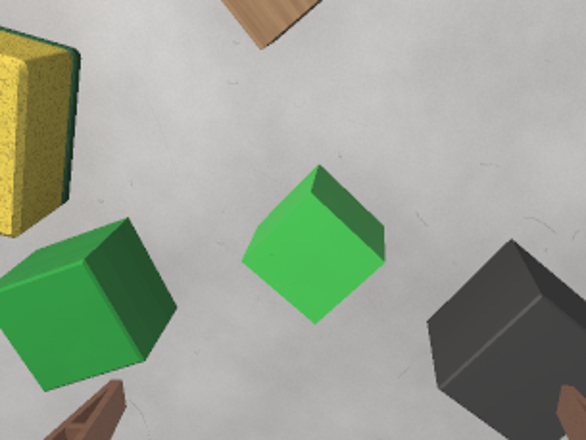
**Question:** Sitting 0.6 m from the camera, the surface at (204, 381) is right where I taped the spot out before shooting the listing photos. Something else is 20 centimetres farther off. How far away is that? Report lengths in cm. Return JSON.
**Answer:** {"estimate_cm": 80}

